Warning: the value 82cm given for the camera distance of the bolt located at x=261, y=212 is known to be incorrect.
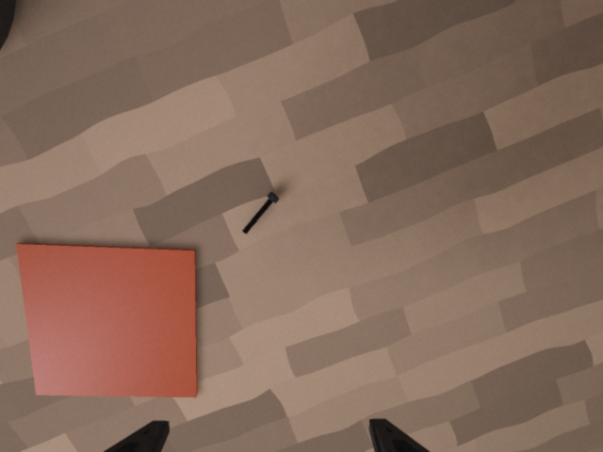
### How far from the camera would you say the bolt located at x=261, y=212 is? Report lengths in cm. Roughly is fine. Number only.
19

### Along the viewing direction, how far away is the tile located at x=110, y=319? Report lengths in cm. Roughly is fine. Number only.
20

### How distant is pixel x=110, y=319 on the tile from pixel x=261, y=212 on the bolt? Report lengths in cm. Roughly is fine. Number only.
10

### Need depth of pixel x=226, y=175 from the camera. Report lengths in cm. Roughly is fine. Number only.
19

